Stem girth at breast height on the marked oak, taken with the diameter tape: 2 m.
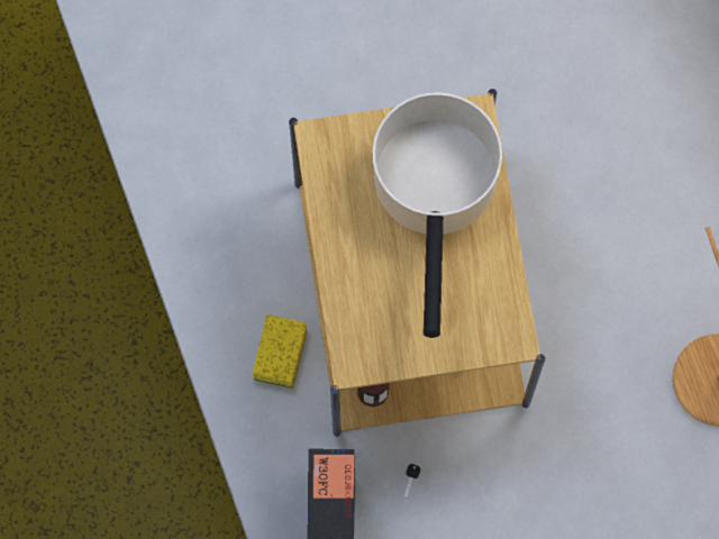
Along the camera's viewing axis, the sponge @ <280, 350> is 3.2 m out.
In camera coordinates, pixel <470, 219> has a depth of 3 m.
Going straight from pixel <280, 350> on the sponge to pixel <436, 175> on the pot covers 0.4 m.
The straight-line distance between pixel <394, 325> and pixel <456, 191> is 0.2 m.
